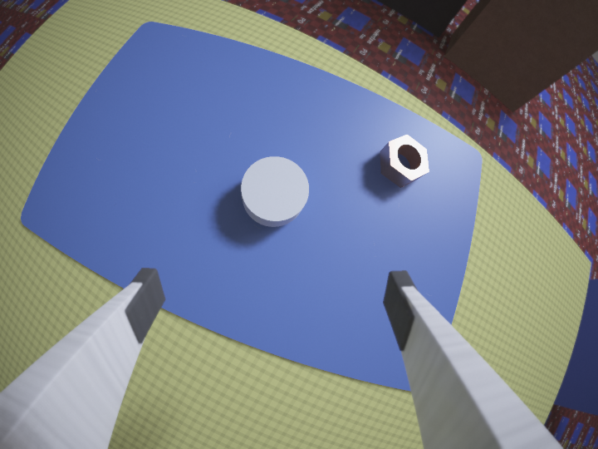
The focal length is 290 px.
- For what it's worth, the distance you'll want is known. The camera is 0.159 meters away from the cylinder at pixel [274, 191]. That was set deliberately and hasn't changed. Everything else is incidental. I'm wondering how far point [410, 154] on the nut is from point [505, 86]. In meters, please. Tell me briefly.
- Straight line: 1.204 meters.
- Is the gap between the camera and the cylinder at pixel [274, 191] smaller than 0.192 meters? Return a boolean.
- True
